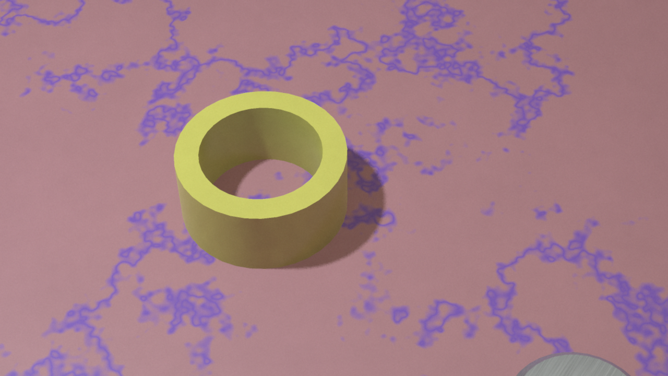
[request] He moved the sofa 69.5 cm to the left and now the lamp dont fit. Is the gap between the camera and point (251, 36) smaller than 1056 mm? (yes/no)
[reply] yes
